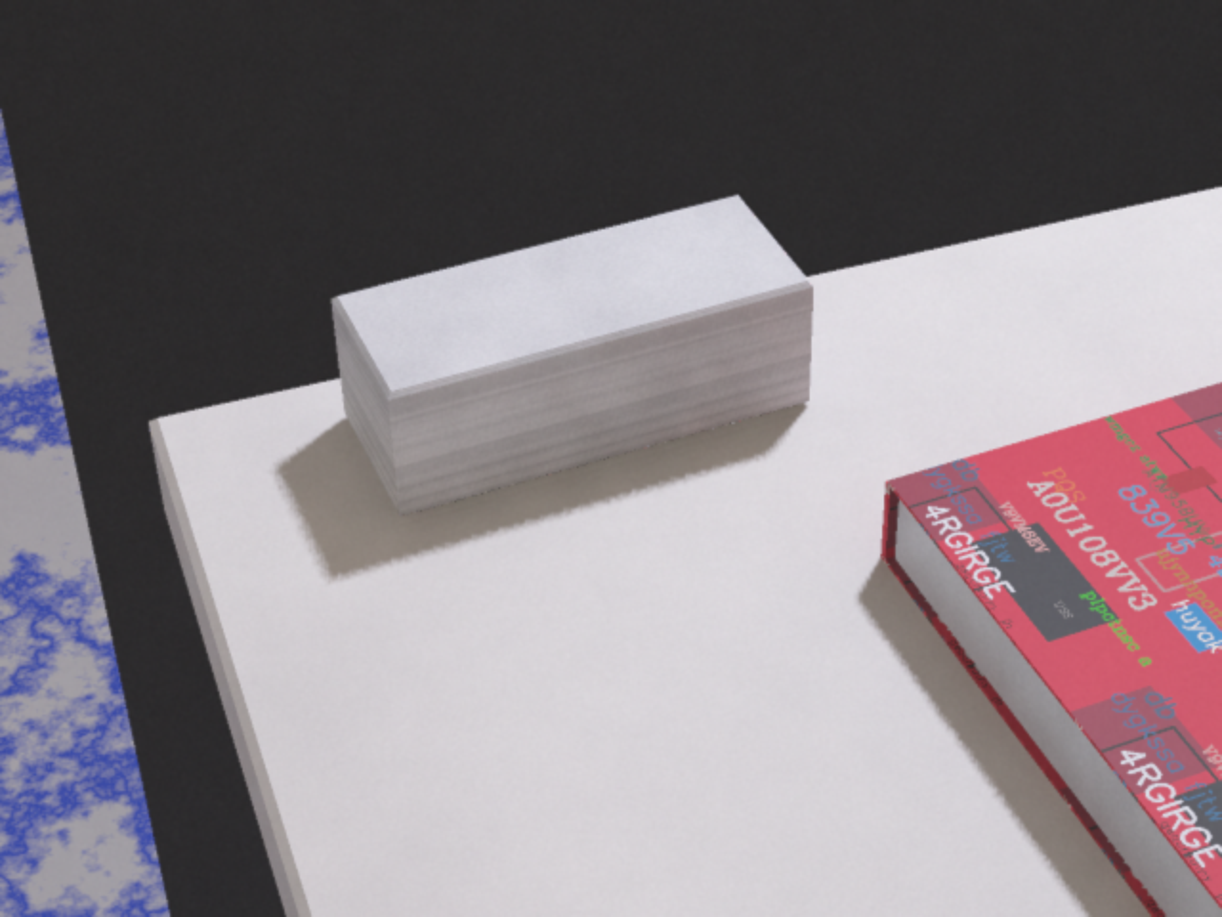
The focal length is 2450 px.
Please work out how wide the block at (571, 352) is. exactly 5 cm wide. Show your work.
Actual span = 5.0 cm (given)
There's nothing to calculate: the width is 5.0 cm.
